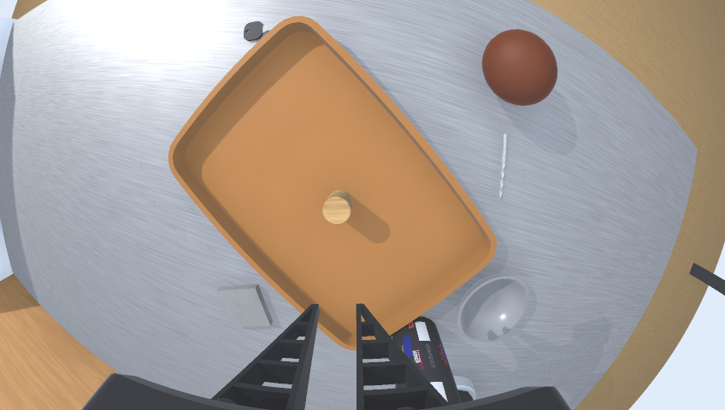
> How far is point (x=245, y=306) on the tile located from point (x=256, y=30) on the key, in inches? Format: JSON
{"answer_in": 11.1}
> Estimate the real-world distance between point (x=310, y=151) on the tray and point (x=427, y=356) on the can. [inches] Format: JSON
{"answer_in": 8.2}
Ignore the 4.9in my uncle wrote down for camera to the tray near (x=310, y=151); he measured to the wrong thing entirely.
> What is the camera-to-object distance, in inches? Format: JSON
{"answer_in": 9.1}
